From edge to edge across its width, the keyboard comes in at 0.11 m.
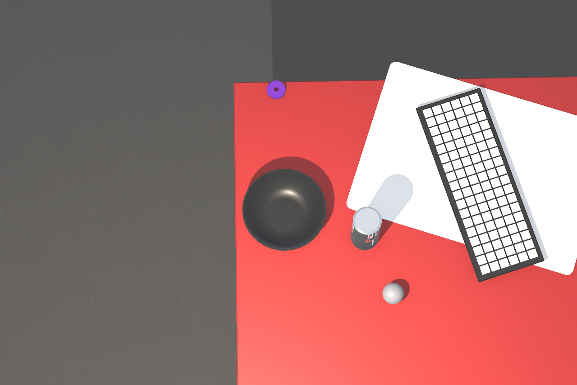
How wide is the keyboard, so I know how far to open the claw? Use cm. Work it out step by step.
Physical span ~ 11.0 cm (from the question)
So the width is 11.0 cm.
